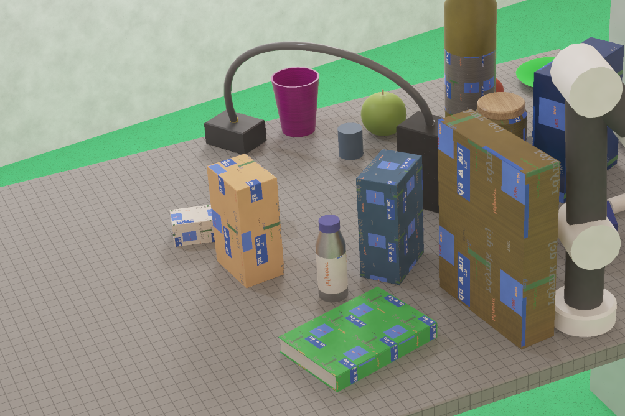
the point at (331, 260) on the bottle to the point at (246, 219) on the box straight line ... 0.14 m
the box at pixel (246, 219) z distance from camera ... 2.01 m
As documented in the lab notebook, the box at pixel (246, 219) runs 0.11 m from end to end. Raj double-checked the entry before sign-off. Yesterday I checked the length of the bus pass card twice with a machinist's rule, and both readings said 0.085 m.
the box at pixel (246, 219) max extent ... 0.11 m
